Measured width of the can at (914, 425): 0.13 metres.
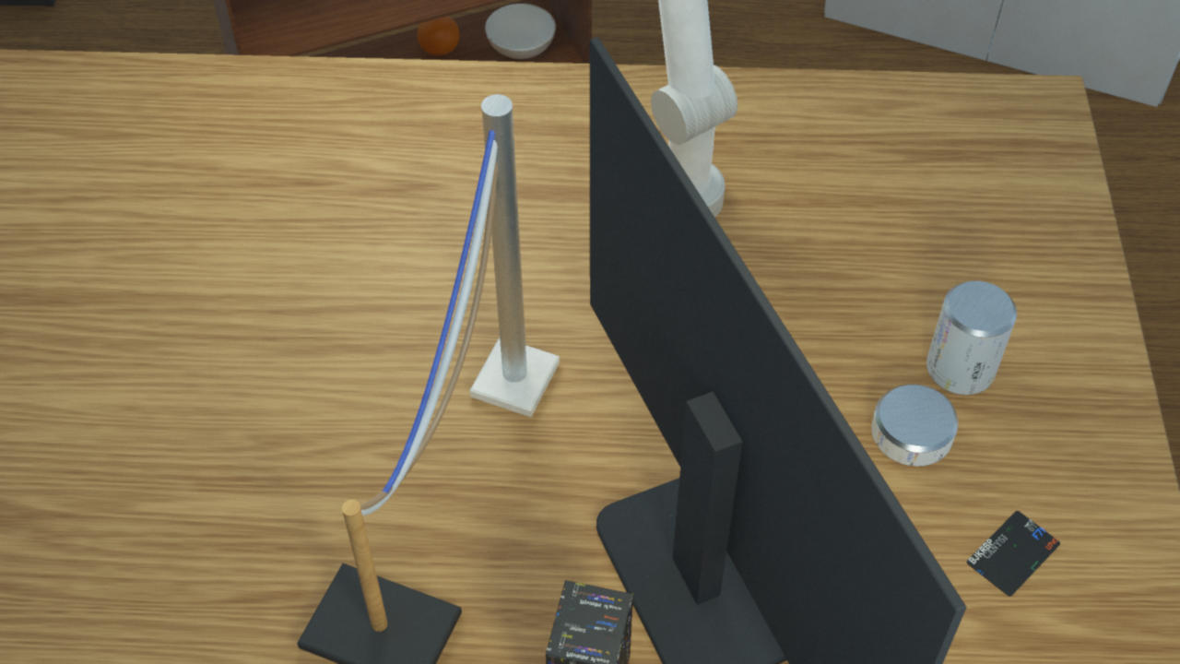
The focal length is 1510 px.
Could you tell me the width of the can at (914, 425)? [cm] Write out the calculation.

Actual size = 13.0 cm (your figure)
There's nothing to calculate: the width is 13.0 cm.
